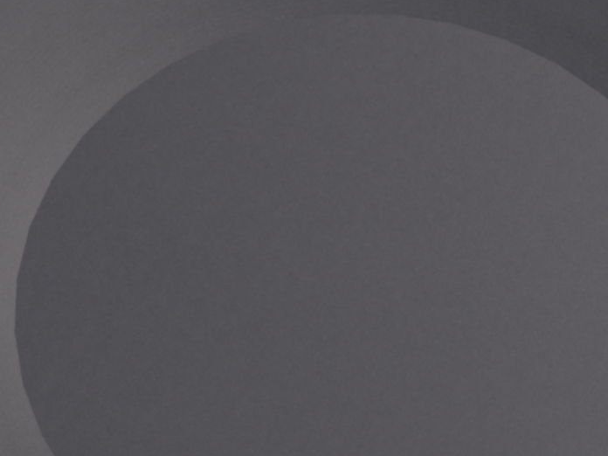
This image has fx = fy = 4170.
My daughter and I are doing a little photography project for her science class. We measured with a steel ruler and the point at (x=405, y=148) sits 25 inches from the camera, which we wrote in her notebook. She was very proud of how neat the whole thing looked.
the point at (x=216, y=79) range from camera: 25.3 inches
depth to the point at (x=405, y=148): 25 inches
